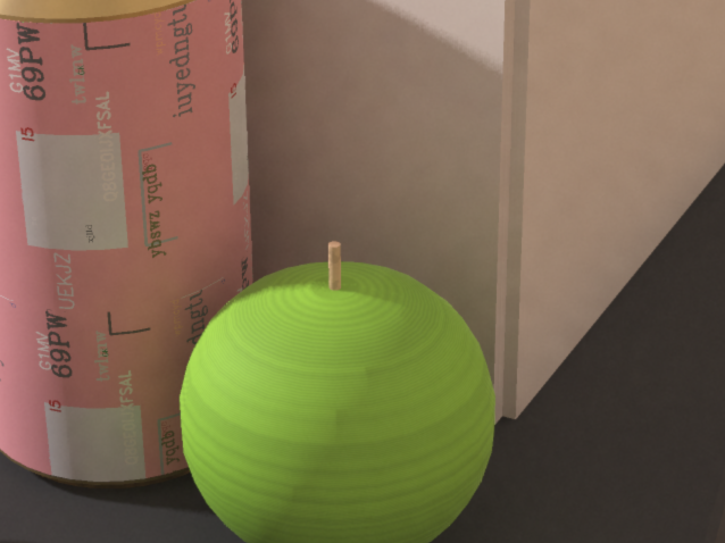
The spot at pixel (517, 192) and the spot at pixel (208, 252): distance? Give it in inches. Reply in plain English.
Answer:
A string stretched from the spot at pixel (517, 192) to the spot at pixel (208, 252) would measure 2.8 inches.
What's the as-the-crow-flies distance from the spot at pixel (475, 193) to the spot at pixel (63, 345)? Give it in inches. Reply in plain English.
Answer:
Straight-line distance, the spot at pixel (475, 193) to the spot at pixel (63, 345): 3.9 inches.
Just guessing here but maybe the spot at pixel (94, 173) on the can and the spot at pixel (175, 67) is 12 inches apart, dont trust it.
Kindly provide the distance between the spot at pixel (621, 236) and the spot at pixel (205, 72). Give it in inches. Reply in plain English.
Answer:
The direct distance between the spot at pixel (621, 236) and the spot at pixel (205, 72) works out to 6 inches.
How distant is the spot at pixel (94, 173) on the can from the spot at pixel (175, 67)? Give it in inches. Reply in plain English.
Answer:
The spot at pixel (94, 173) on the can and the spot at pixel (175, 67) are 1.1 inches apart.
